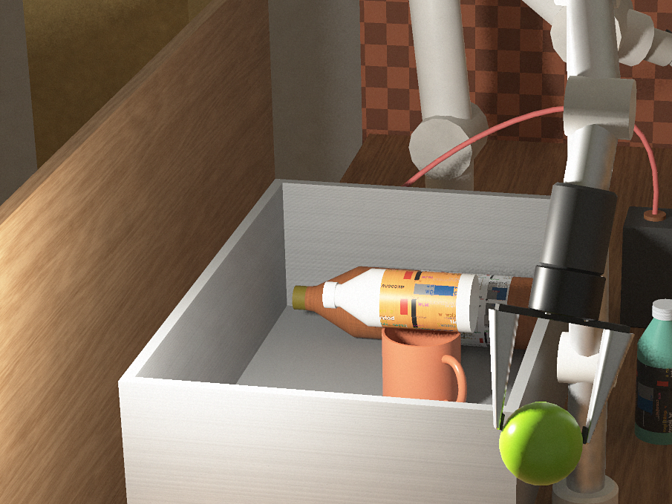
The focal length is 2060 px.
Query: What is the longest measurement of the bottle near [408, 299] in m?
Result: around 0.18 metres
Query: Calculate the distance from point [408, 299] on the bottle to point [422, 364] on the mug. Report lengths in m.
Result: around 0.07 metres
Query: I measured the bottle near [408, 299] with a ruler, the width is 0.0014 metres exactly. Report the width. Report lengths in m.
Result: 0.0014 metres can't be right. It looks like about 0.06 metres.
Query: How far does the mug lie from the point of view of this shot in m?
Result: around 2.29 metres
